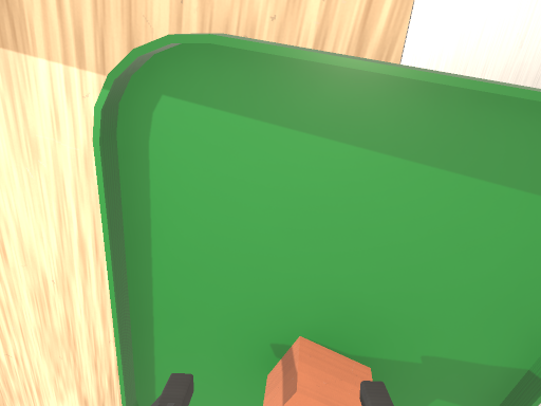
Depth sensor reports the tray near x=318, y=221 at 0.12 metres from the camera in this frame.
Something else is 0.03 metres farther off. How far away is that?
0.15 metres.

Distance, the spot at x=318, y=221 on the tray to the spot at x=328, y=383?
0.068 metres.

